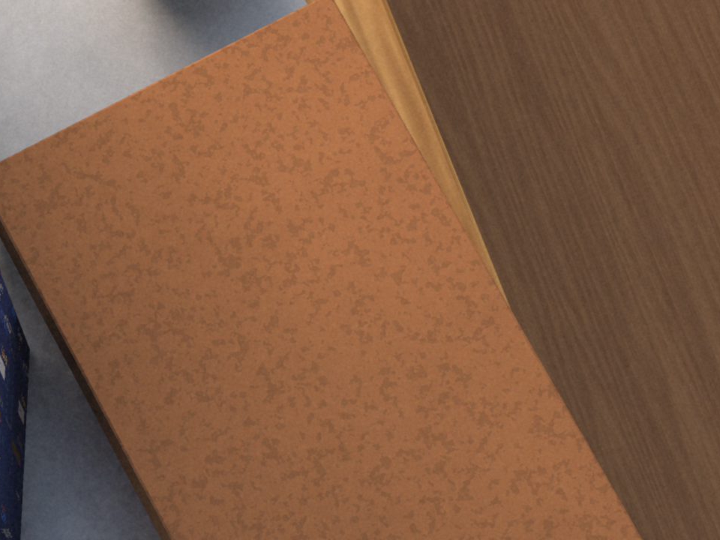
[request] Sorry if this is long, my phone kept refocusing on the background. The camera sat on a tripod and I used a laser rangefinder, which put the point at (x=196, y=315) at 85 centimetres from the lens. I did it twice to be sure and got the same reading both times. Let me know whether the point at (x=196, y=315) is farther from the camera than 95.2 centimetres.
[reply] No
